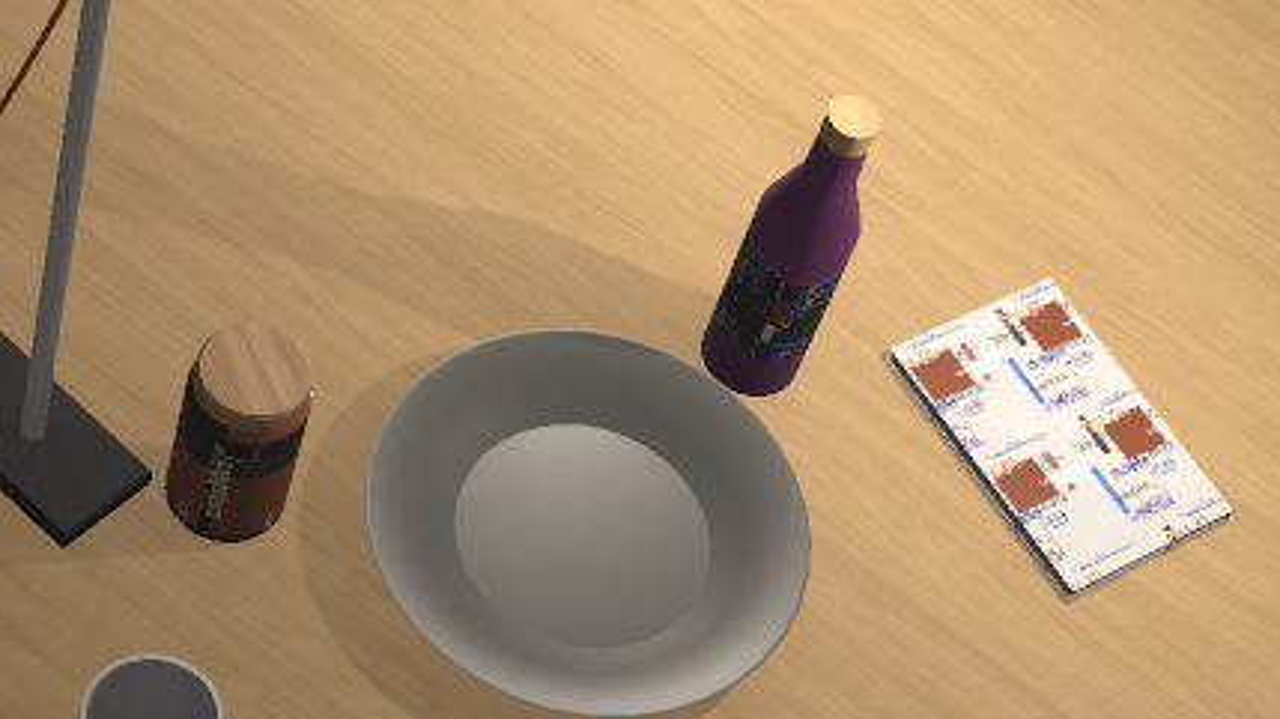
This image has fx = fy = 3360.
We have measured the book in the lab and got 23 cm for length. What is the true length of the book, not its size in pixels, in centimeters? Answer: 23 cm
